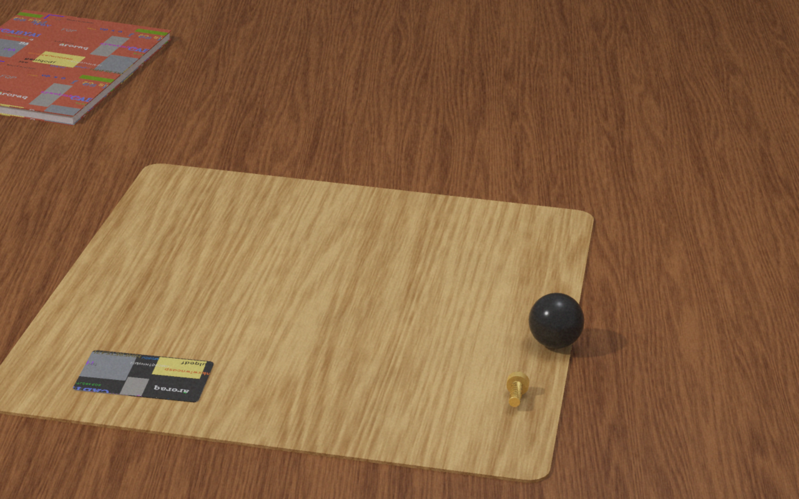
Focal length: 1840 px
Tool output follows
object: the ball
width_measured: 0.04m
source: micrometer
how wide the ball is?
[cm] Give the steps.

Actual span ≈ 4.0 cm (from the question)
No estimate is needed, so the answer is 4.0 cm.
